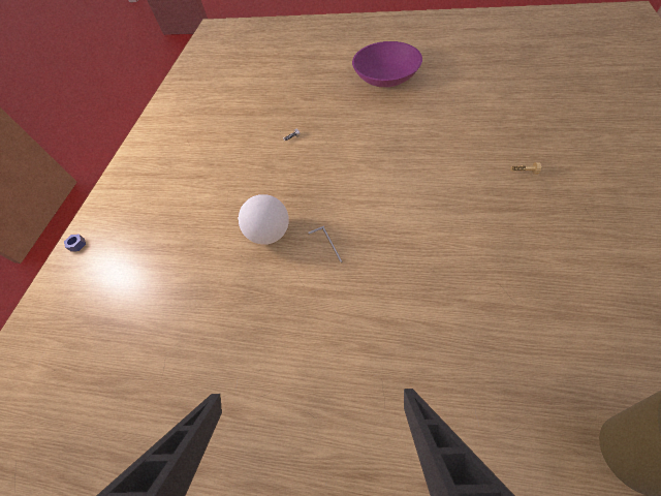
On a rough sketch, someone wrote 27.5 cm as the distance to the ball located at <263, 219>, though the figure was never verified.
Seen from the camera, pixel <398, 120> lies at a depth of 50.8 cm.
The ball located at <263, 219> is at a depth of 36.9 cm.
